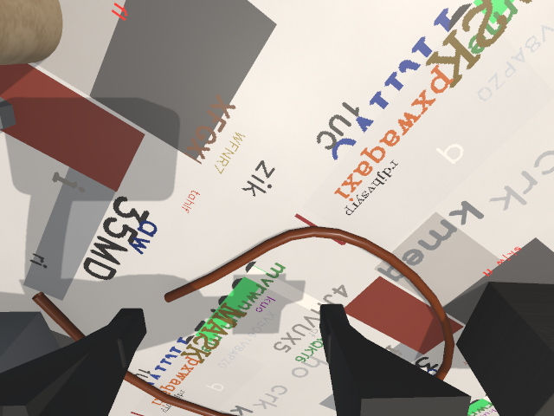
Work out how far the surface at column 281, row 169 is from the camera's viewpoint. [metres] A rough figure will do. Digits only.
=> 0.13
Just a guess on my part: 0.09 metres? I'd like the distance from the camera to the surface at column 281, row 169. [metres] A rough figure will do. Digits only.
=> 0.13
